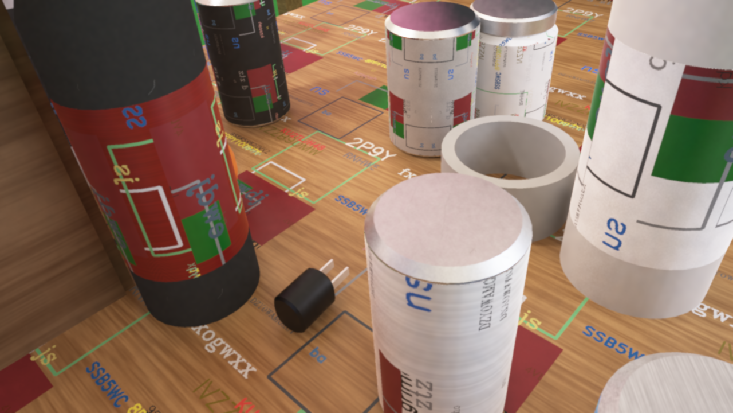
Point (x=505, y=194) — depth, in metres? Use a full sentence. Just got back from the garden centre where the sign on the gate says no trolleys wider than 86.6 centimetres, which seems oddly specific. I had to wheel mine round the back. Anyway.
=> Measured from the camera, point (x=505, y=194) is 0.224 meters away.
